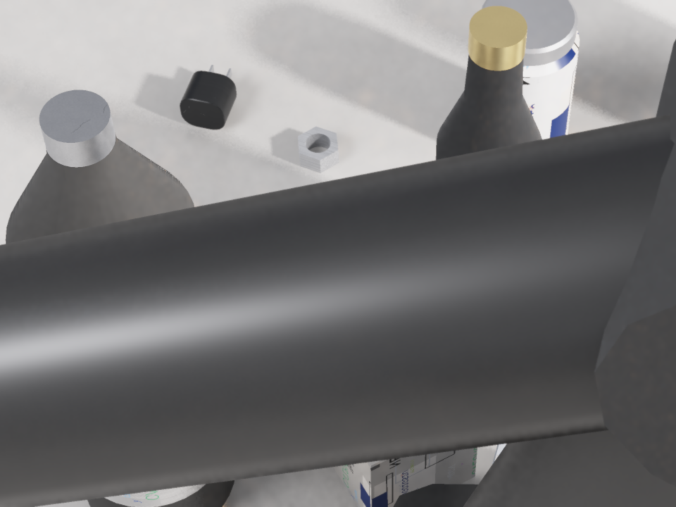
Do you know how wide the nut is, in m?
0.025 m
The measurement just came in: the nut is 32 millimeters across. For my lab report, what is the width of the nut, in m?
0.032 m
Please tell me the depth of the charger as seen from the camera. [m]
1.349 m
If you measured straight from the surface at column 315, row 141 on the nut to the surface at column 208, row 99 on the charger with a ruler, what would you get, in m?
0.095 m
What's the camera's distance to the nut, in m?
1.36 m
